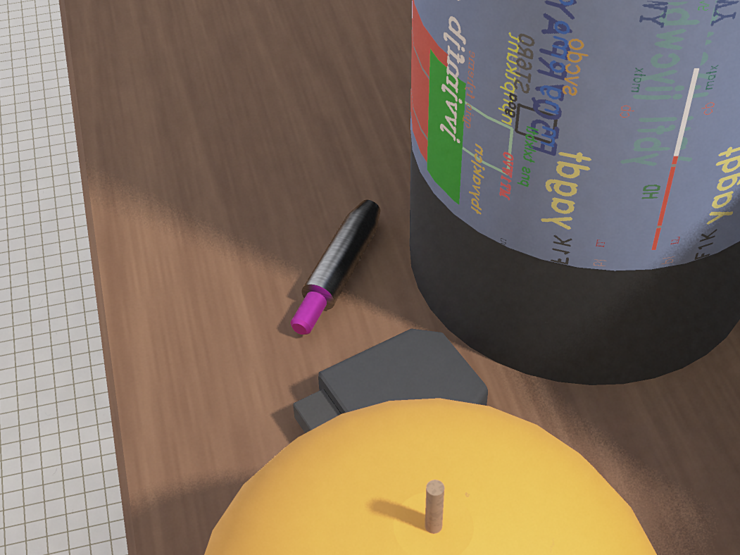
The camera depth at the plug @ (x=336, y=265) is 11.4 inches.
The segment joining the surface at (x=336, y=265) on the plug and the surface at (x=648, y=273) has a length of 3.2 inches.
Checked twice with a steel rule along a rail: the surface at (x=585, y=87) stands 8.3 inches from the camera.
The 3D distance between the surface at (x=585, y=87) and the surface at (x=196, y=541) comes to 4.9 inches.
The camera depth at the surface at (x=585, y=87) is 8.3 inches.
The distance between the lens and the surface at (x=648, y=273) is 9.6 inches.
